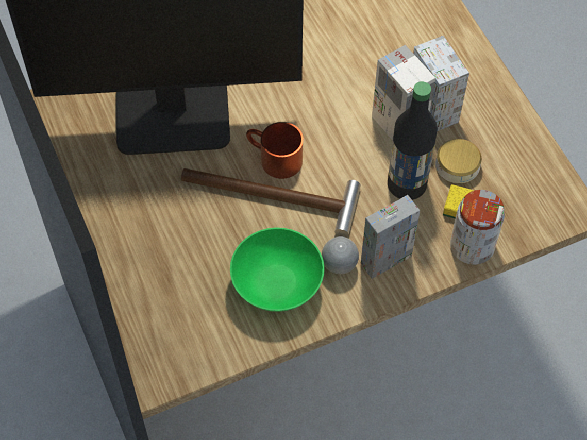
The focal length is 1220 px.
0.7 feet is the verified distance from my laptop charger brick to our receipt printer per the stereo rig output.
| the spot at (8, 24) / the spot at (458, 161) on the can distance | 6 feet |
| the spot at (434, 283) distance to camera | 7 feet |
